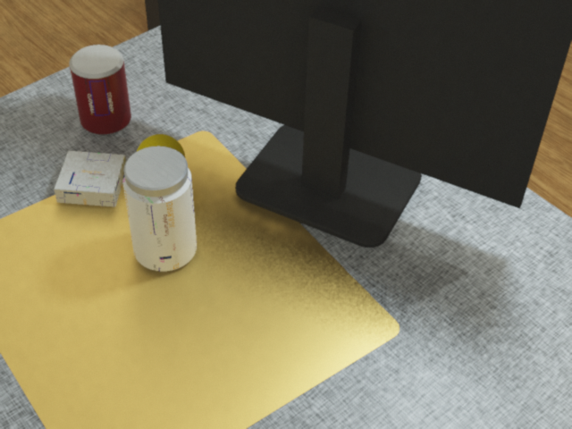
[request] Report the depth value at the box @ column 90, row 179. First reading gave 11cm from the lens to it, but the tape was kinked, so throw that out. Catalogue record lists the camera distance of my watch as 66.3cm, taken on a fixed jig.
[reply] 118.9cm.
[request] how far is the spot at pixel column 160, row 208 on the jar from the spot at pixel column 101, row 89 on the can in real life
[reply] 27.8cm.
